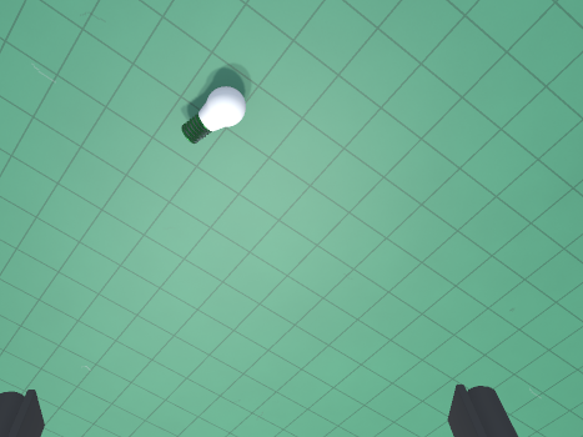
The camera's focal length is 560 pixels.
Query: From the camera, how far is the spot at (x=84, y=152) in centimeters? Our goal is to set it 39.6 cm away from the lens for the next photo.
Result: 29.6
